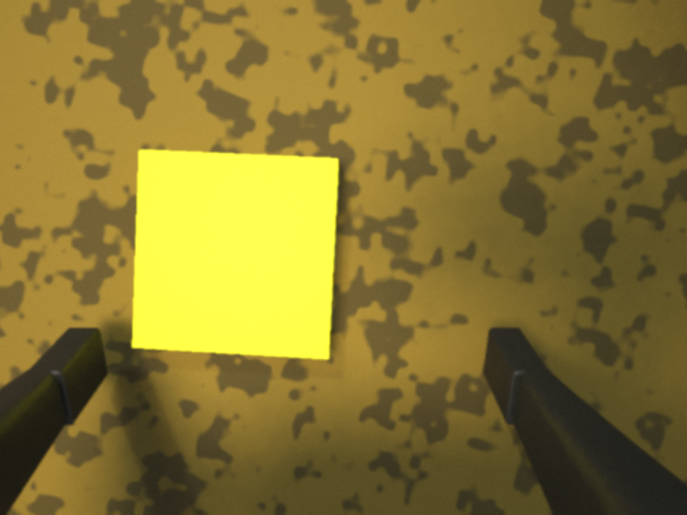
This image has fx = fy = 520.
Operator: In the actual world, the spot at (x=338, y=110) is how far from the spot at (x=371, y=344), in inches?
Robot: roughly 2.6 in
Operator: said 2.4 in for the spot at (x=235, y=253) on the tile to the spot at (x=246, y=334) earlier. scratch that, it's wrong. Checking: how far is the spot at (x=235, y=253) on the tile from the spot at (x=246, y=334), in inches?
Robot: roughly 0.9 in
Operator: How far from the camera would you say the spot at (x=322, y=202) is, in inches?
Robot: Maybe 5.4 in.
